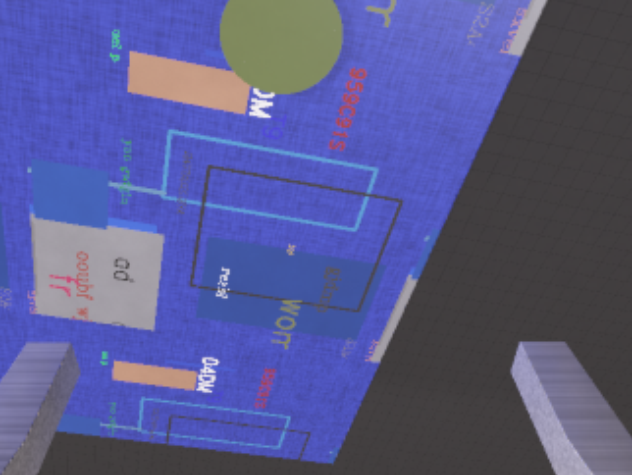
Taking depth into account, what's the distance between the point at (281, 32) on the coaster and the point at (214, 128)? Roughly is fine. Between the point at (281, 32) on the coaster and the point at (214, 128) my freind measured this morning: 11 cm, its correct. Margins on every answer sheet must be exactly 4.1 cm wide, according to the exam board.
11 cm
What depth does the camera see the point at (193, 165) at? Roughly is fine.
50 cm
